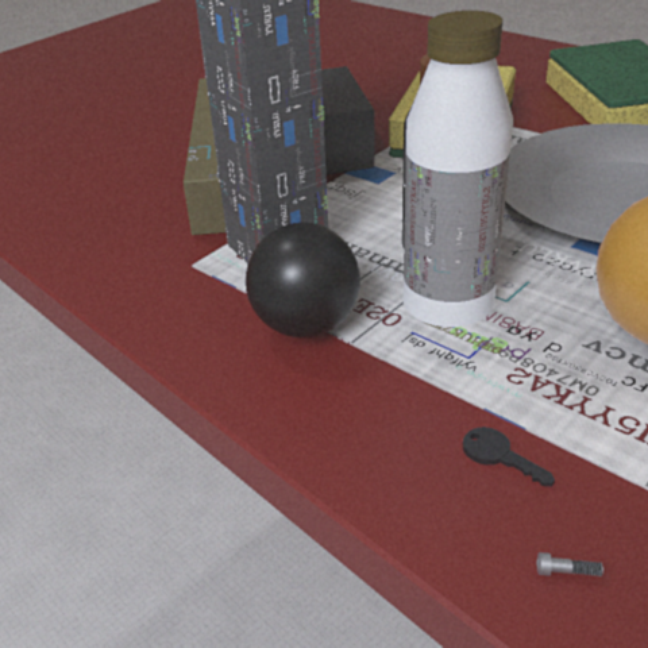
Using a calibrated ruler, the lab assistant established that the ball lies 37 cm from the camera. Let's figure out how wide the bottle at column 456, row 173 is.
4.4 cm.
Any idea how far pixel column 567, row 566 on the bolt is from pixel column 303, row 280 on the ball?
16.1 cm.
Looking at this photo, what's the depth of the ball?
37 cm.
